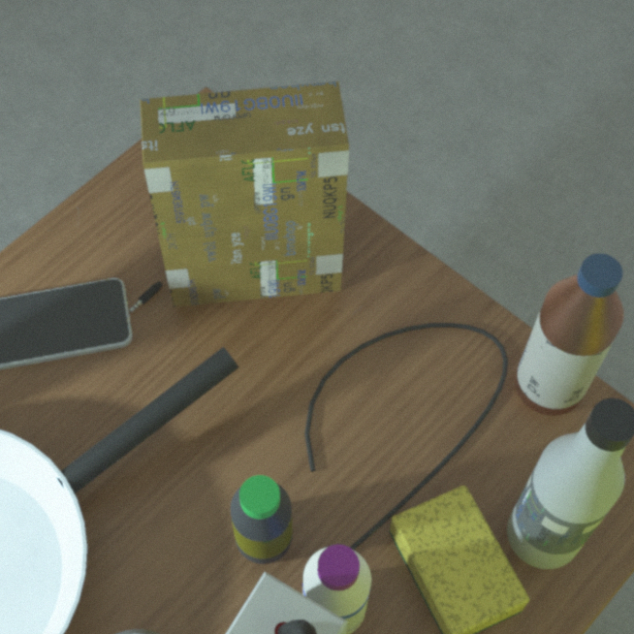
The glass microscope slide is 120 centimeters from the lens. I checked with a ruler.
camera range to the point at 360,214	104.8 centimeters.
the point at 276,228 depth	90.2 centimeters.
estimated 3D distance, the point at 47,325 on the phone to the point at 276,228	23.8 centimeters.
